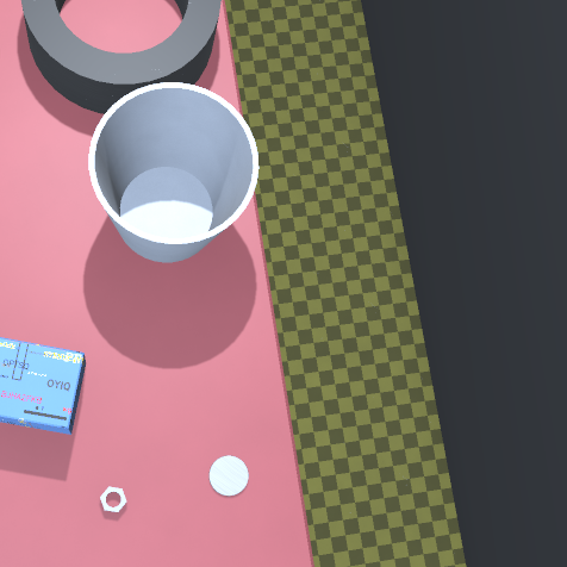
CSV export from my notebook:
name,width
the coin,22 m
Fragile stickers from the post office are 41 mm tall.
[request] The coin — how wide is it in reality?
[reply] It looks closer to 22 mm, so I'd double-check that 22 m.
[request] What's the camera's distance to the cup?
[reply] About 635 mm from the camera.
